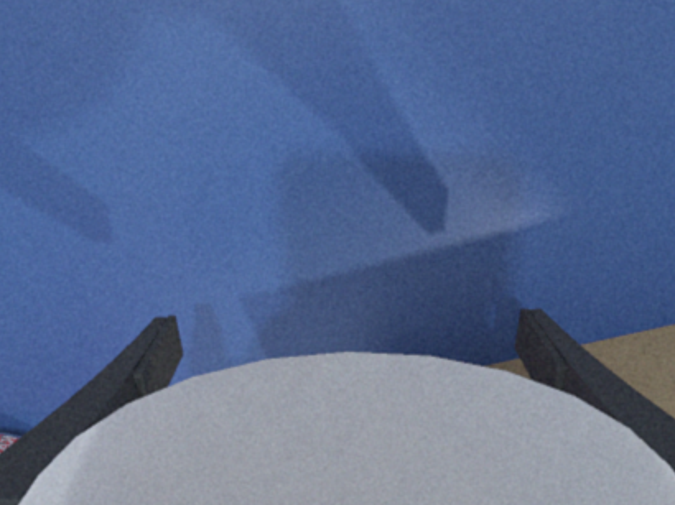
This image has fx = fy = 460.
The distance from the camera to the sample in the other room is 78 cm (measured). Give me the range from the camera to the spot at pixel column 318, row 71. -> 10.7 cm
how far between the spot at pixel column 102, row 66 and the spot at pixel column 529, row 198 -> 11.2 cm
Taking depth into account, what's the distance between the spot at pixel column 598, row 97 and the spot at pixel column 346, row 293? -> 8.3 cm
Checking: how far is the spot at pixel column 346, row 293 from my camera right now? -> 13.6 cm
